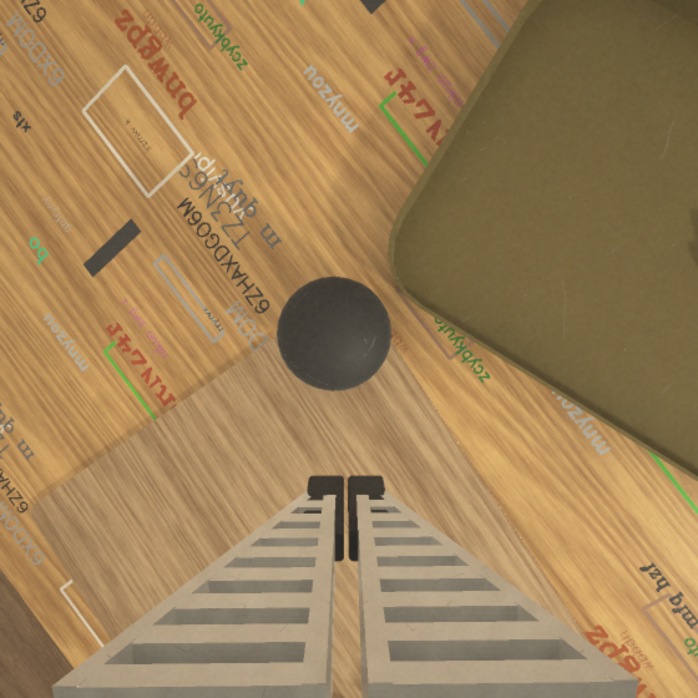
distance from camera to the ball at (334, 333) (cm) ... 19.1
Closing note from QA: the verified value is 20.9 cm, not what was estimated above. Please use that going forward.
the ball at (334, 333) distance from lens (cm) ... 20.9
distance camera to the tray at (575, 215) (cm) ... 24.3
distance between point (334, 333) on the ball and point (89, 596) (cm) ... 28.4
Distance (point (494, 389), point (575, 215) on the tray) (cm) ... 10.7
